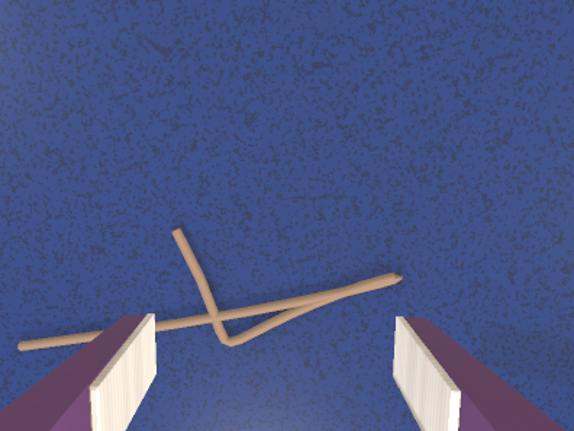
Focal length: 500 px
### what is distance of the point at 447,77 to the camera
206 millimetres

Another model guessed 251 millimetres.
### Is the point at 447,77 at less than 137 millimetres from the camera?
no

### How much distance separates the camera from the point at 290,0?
200 millimetres

